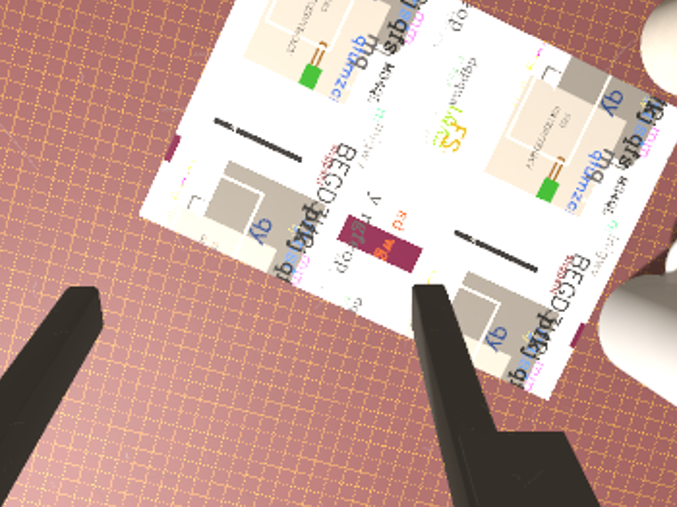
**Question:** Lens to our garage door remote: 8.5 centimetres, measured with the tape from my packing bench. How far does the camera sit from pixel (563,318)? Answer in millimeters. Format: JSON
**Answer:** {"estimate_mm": 449}

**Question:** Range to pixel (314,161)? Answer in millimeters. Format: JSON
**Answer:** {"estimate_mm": 418}

